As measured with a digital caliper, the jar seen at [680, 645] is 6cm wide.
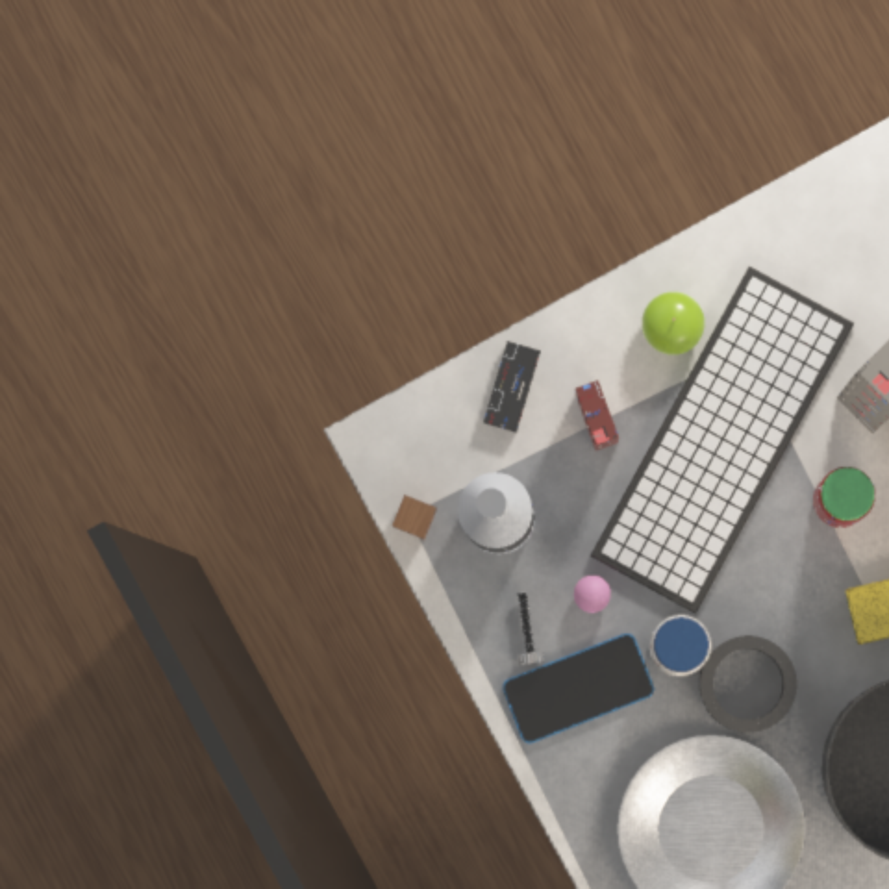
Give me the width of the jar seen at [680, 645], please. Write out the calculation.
True span = 6.0 cm (as stated)
There's nothing to calculate: the width is 6.0 cm.
